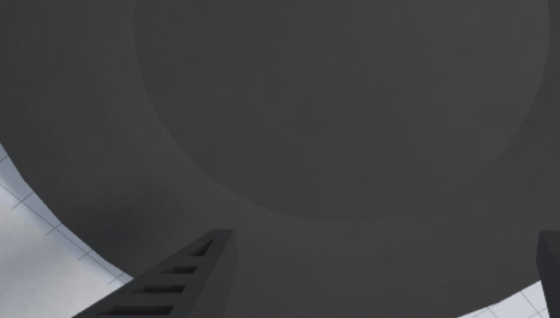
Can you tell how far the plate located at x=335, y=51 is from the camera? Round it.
24 cm

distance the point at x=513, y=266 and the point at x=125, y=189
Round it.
16 cm

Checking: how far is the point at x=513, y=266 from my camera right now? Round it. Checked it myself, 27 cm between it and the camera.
27 cm

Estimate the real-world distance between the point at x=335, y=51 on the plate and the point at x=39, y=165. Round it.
12 cm

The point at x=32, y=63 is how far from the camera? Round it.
24 cm

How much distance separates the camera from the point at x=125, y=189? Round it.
27 cm

